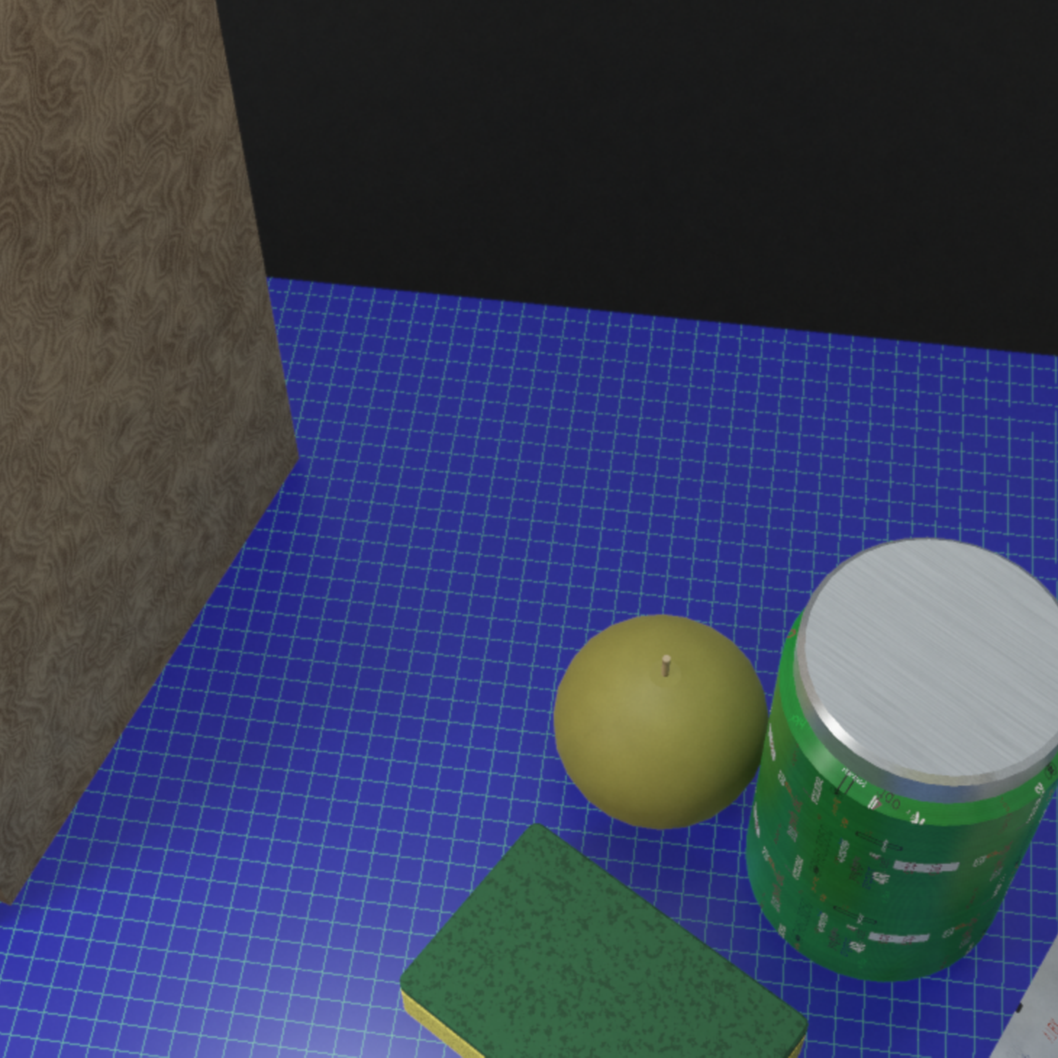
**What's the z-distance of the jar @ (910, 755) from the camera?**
It's about 54.7cm away.

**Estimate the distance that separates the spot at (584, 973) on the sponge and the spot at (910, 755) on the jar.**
About 15cm.

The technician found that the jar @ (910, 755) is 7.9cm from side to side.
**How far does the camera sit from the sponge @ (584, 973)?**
Depth: 62.6cm.

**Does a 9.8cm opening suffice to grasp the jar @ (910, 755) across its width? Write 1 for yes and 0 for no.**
1

